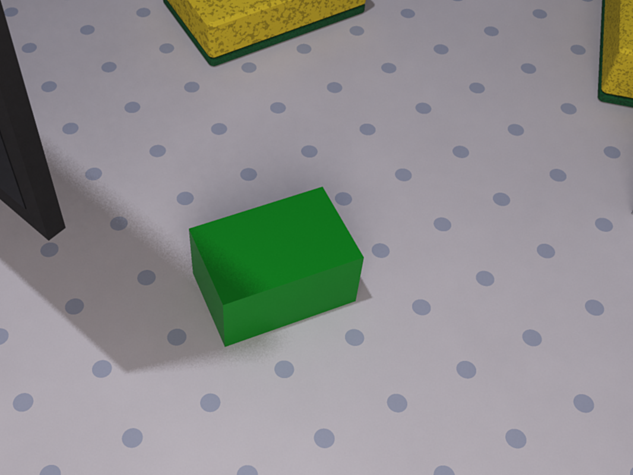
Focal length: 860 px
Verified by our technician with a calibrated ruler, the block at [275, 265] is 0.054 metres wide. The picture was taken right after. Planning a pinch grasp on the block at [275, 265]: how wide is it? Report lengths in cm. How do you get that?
Real size = 5.4 cm (given)
Answer: 5.4 cm
